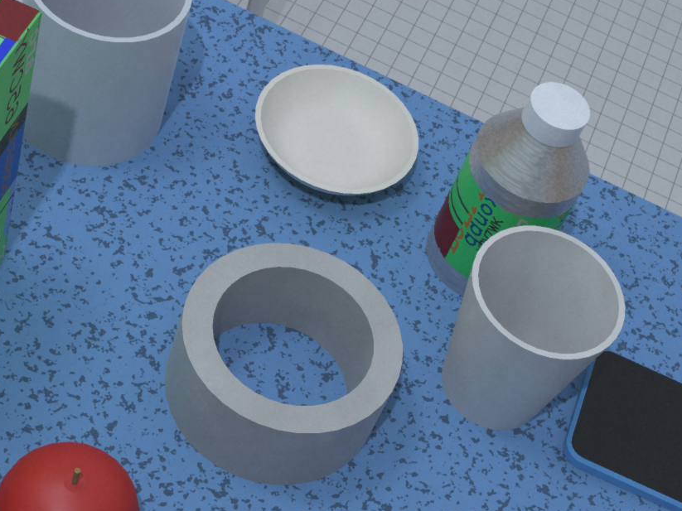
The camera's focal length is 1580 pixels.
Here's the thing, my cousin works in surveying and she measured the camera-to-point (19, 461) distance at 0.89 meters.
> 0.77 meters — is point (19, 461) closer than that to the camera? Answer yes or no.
No.
